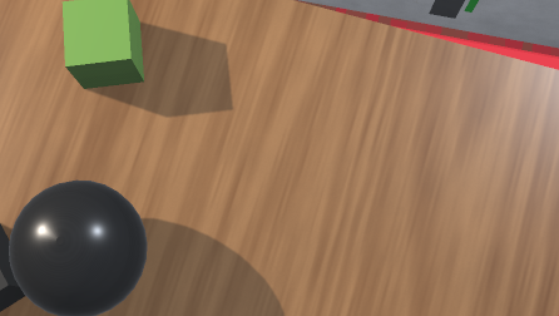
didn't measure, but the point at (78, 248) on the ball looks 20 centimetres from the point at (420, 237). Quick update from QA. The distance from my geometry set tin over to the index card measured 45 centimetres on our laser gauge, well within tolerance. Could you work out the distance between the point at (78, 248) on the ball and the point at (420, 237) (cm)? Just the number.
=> 17.5
